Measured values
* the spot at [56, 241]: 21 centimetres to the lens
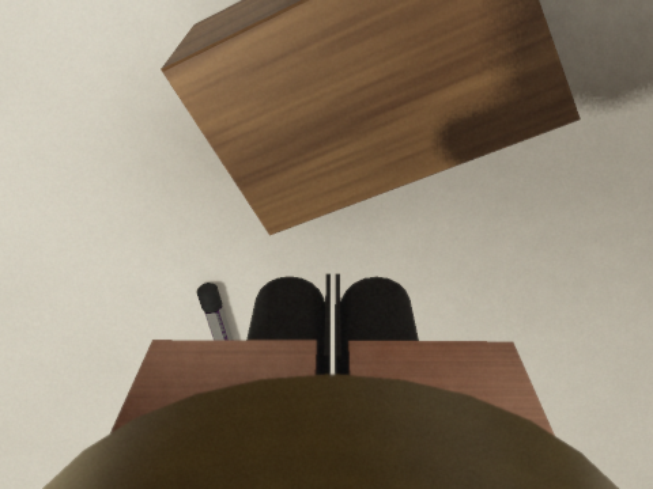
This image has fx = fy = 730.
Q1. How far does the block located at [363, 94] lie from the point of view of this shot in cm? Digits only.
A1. 14.4

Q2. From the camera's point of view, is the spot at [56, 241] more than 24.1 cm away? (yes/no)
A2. no

